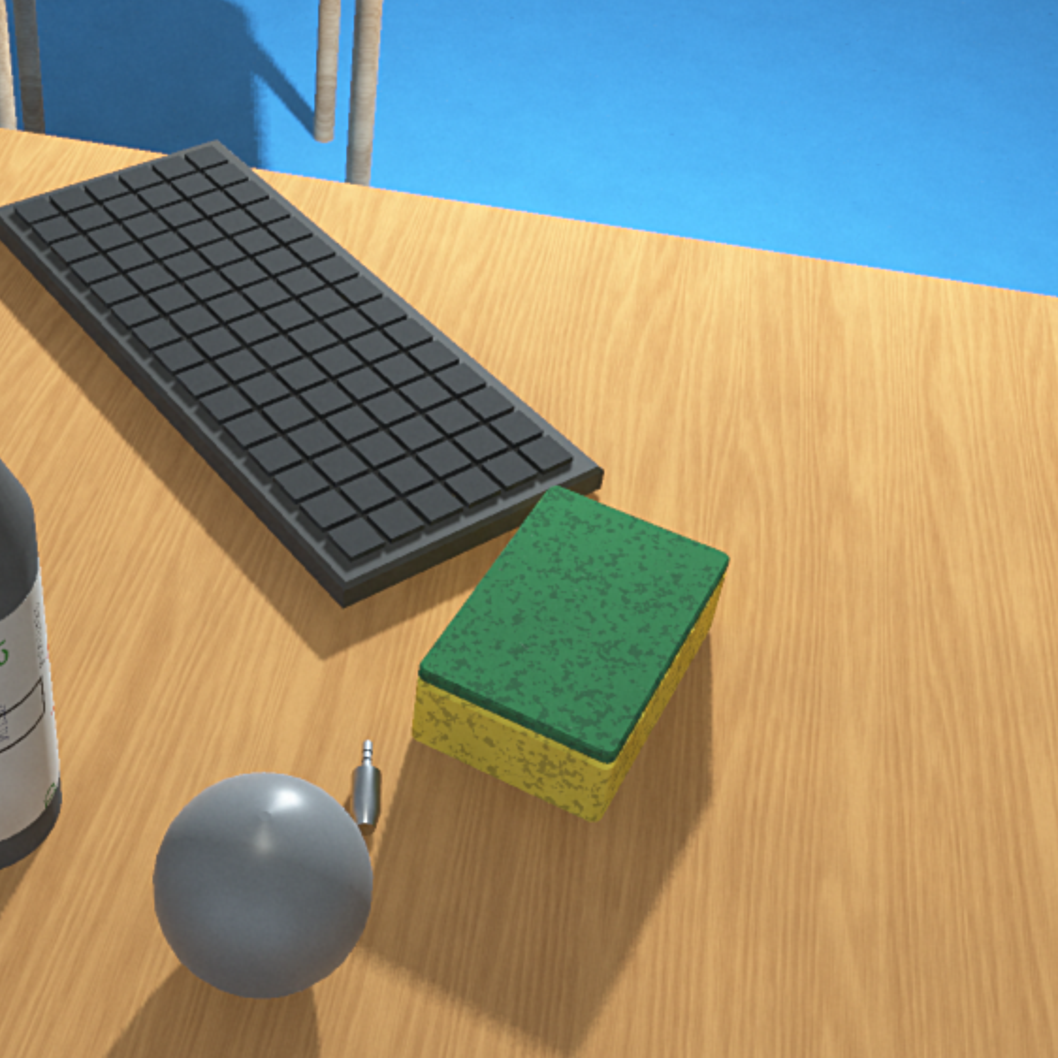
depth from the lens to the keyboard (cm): 73
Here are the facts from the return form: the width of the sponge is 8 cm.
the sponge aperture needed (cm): 8
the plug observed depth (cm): 60
